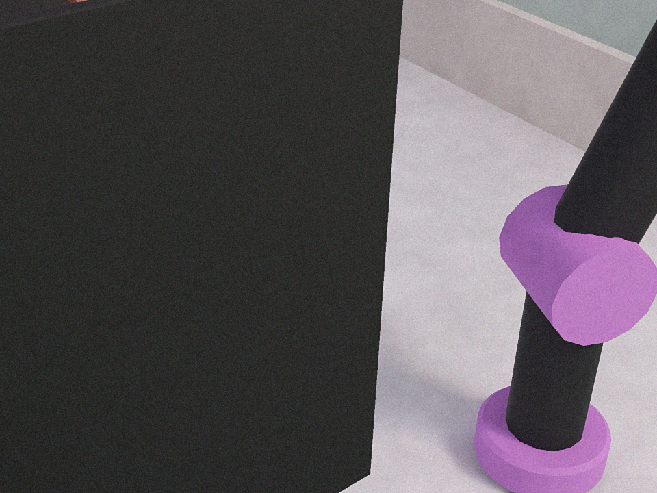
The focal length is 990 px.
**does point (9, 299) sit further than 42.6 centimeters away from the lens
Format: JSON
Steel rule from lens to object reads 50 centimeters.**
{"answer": true}

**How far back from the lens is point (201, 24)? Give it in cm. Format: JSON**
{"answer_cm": 50.1}

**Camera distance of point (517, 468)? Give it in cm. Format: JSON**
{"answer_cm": 97.4}

